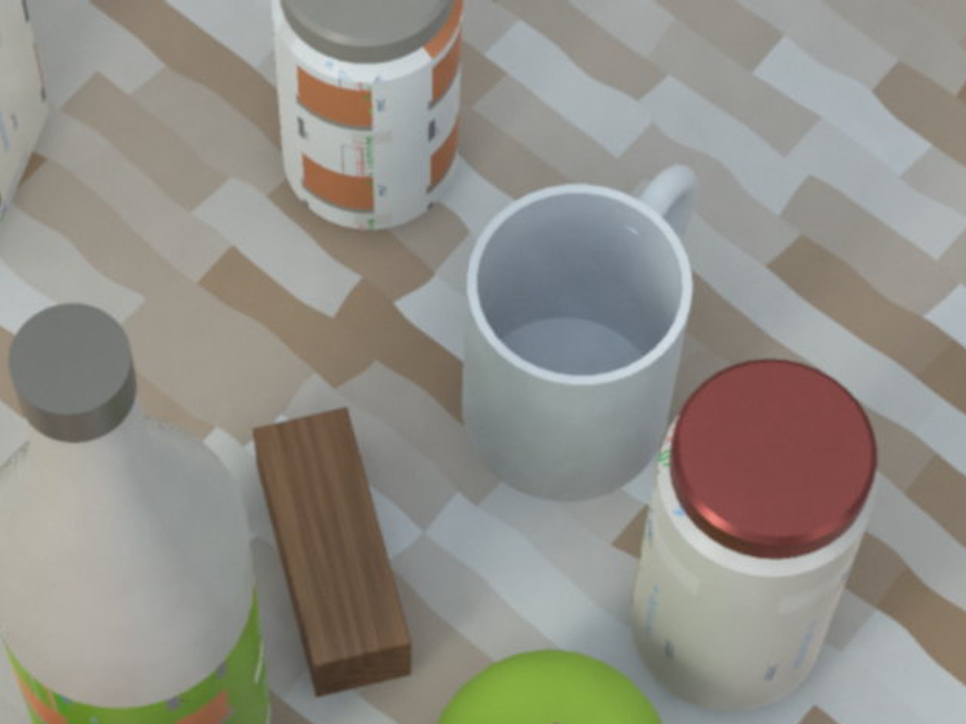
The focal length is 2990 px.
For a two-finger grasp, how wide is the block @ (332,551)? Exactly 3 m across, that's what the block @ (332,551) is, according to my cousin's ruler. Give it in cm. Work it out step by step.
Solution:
3 m can't be right, so I'll go by the picture.
Distance from the camera ≈ 99.4 cm
Edge pixels: (283, 564), (382, 538)
Size in pixels = √((382 − 283)² + (564 − 538)²) = 102 px
Real size = distance from the camera × size in pixels ÷ focal length = 99.4 × 102 ÷ 2990 = 3.4 cm
